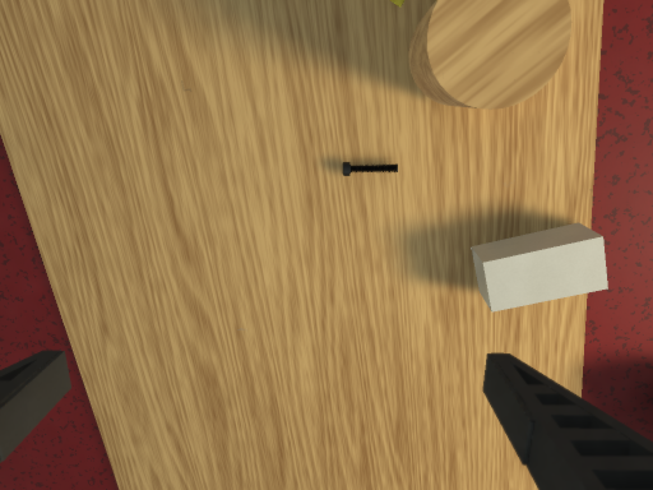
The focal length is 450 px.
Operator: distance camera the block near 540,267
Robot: I'd say 19 cm.
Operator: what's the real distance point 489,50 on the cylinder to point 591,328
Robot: My estimate is 15 cm.
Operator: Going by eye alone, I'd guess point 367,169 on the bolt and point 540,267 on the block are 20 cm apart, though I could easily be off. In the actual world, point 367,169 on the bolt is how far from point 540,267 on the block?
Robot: Estimated: 8 cm.
